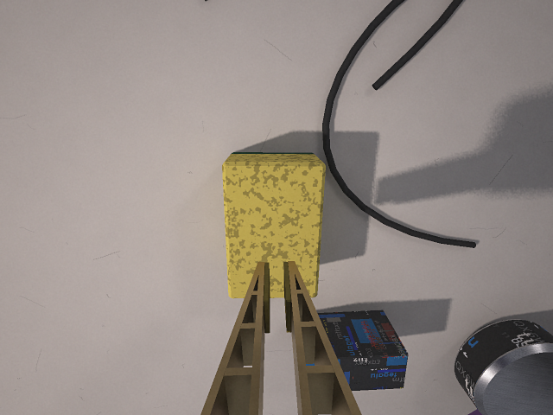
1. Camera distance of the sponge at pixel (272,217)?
17cm
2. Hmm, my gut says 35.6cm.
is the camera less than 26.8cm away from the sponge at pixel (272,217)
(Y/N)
Y
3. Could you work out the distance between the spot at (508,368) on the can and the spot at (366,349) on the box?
11.6cm
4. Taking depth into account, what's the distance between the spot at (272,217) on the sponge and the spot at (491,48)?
17.1cm
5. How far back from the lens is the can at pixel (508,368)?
21.9cm
